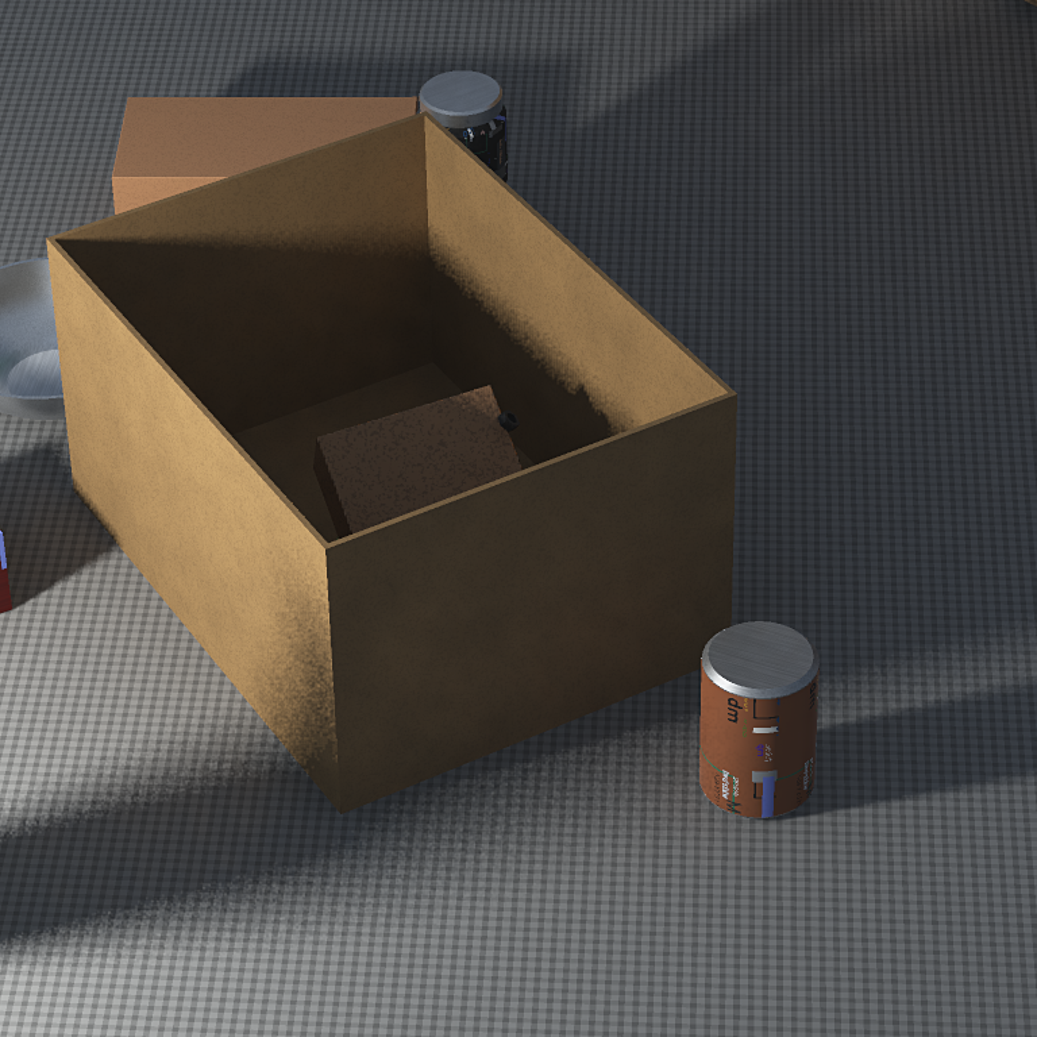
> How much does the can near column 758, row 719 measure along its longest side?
Approx. 13cm
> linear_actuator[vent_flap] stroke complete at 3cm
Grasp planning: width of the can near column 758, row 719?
Approx. 7cm
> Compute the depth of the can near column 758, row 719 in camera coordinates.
Approx. 239cm
